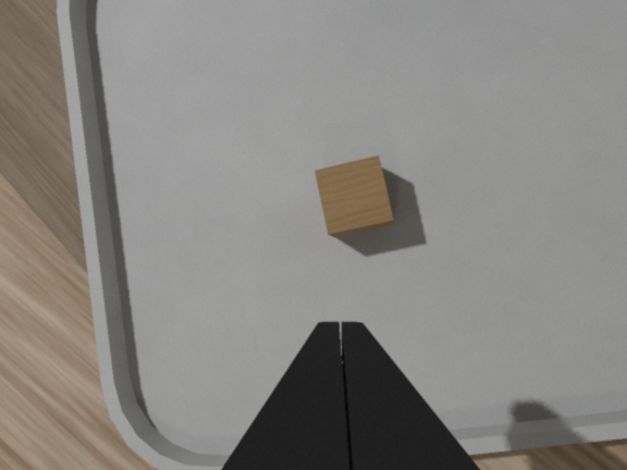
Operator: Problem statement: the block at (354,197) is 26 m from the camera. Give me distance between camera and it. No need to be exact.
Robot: I think there's been a mix-up: it looks like 26 cm, not 26 m.
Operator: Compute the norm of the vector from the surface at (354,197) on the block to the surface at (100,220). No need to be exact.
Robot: 14 cm
